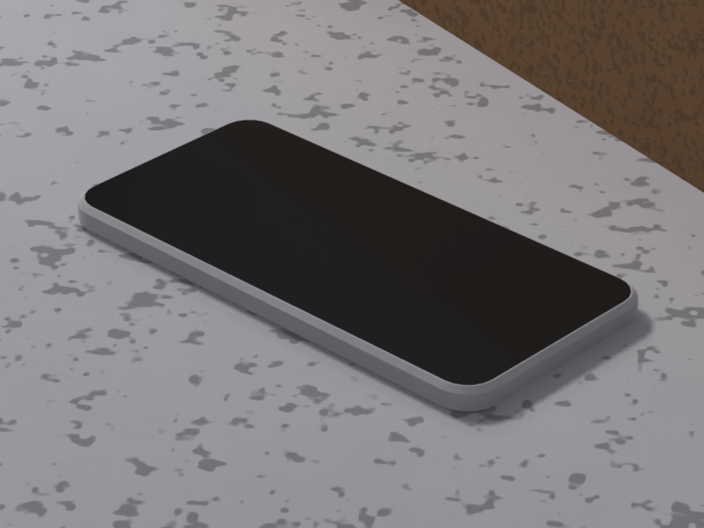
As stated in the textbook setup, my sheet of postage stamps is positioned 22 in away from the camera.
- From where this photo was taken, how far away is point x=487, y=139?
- Close to 33.1 in.
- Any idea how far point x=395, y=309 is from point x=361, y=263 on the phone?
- I'd say 1 in.
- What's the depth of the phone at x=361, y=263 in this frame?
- I'd say 29.9 in.
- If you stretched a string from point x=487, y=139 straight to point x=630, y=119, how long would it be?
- Approximately 1.7 in.
